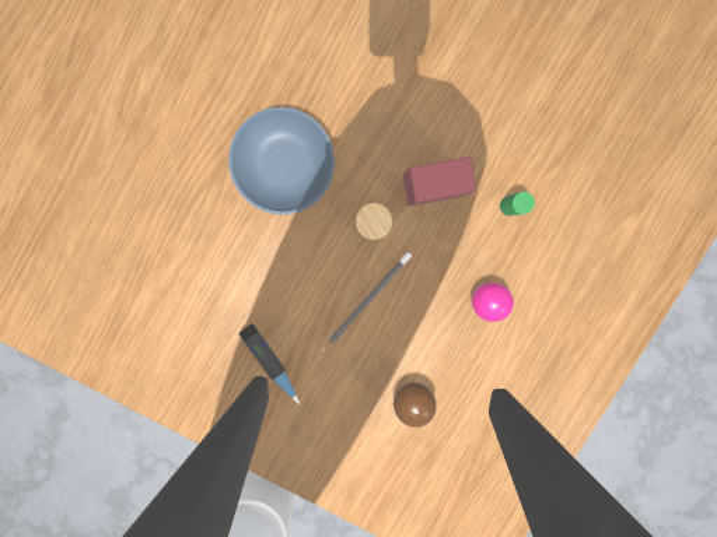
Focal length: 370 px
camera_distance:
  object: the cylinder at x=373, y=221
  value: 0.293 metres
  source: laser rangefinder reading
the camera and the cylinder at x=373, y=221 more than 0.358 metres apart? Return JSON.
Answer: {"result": false}
